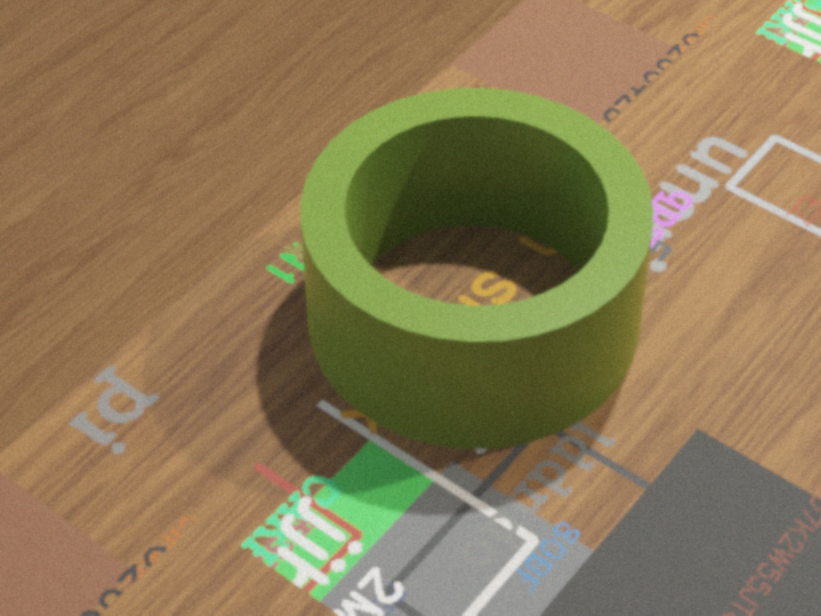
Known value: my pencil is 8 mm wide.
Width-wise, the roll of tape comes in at 96 mm.
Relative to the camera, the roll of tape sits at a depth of 559 mm.
